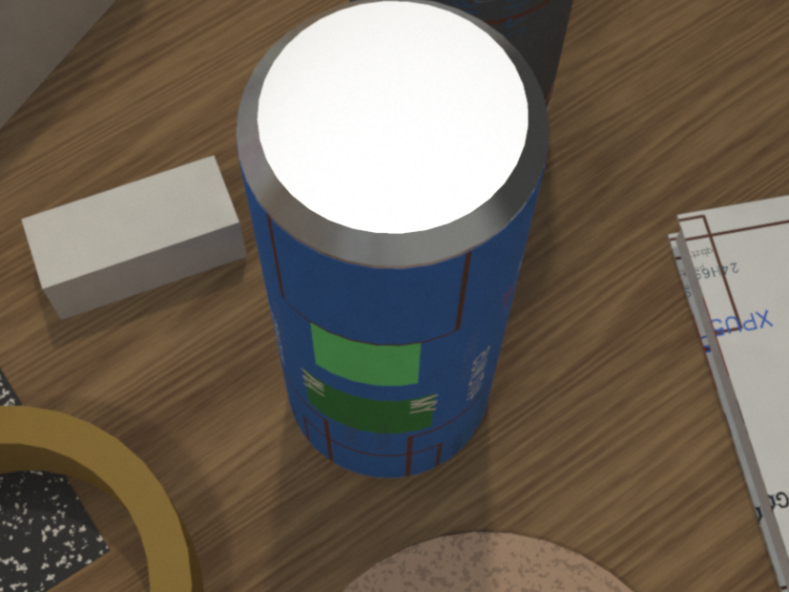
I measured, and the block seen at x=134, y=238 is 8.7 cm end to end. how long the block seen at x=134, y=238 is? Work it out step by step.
True size ≈ 8.7 cm (from the question)
There's nothing to calculate: the length is 8.7 cm.
